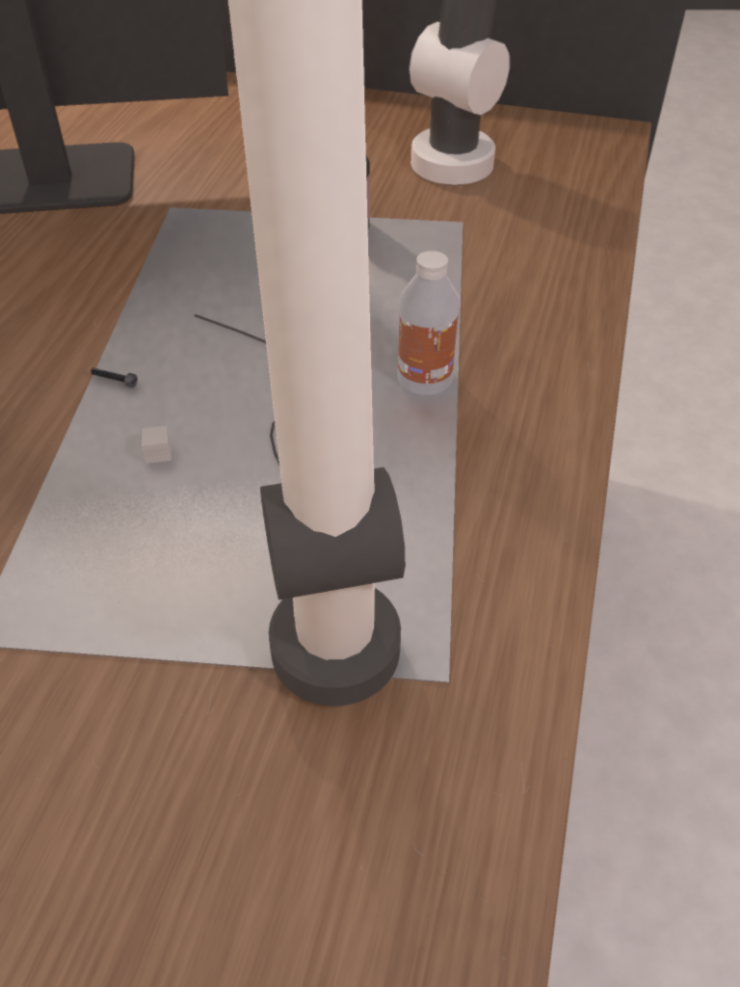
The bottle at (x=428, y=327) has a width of 2.3 inches.
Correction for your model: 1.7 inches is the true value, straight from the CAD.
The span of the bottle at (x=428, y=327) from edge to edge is 1.7 inches.
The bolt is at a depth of 28 inches.
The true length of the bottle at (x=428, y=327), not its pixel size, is 4.5 inches.
